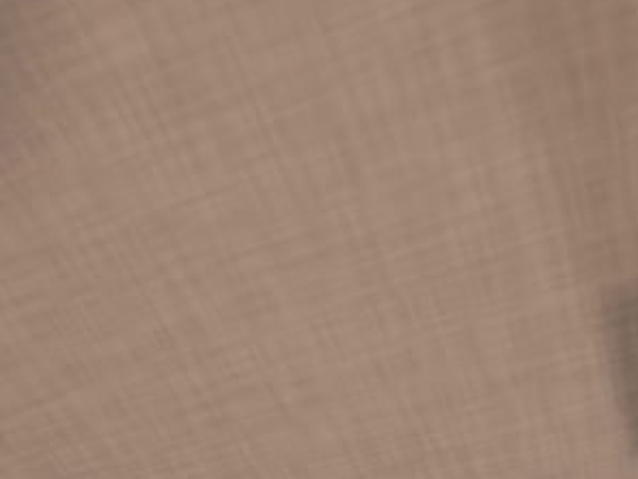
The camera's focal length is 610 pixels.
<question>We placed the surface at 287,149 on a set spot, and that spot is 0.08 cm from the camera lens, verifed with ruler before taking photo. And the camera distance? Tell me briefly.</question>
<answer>About 0.08 m, going by the photo. Is 0.08 cm a typo?</answer>
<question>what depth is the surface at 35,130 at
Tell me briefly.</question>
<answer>Approximately 0.08 m.</answer>
